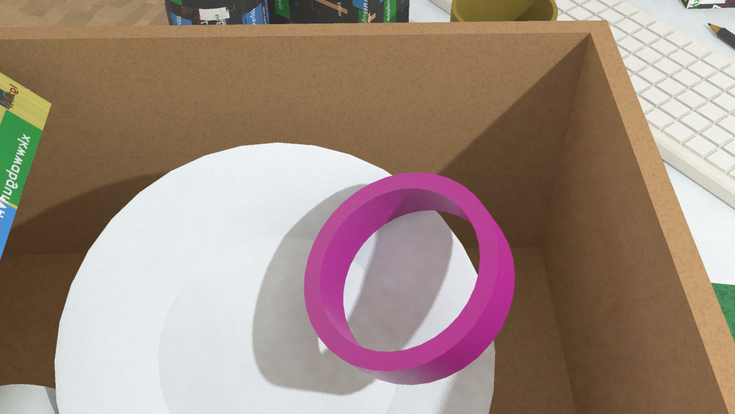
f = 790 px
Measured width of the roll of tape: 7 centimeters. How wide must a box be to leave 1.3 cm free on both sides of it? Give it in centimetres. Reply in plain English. That comes to 9.6 cm.
